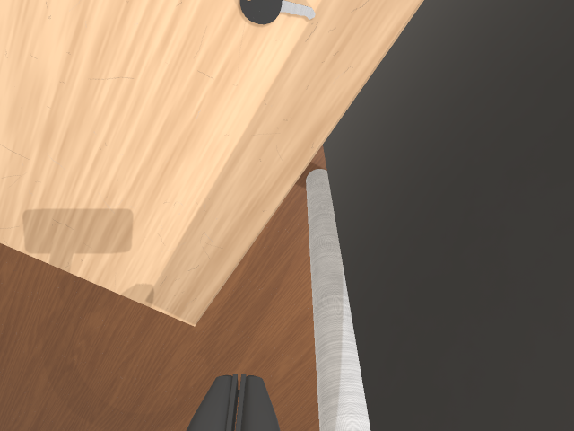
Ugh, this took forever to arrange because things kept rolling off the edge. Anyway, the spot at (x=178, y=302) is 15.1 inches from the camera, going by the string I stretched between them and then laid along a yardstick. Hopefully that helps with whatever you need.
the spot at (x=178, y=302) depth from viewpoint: 15.1 inches
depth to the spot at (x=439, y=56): 29.7 inches
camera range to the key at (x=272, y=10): 9.9 inches
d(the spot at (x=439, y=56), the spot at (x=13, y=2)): 27.6 inches
